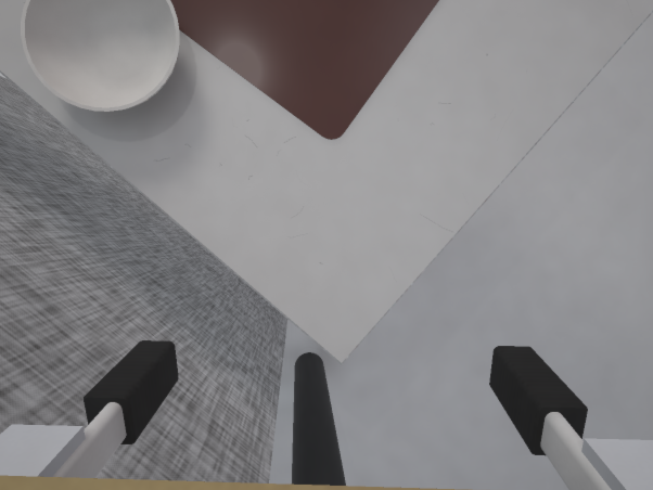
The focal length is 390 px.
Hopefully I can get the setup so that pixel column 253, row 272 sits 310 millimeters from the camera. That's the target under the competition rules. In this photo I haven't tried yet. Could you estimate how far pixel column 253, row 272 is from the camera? ~367 millimeters.
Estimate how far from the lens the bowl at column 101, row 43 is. ~343 millimeters.
